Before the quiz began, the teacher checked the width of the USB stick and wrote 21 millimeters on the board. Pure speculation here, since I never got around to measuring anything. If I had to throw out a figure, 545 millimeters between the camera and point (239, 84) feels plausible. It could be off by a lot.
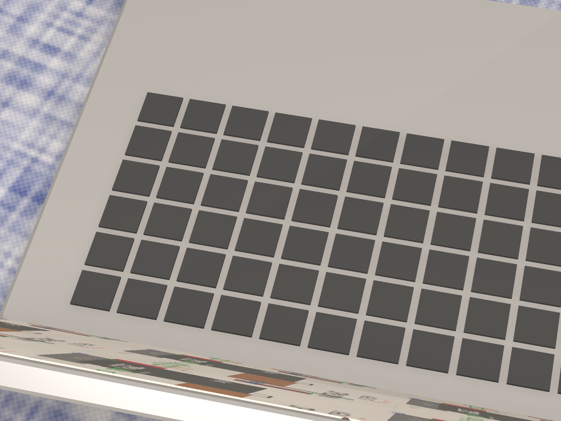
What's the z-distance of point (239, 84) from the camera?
The depth is 637 millimeters.

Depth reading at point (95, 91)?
That's 637 millimeters.

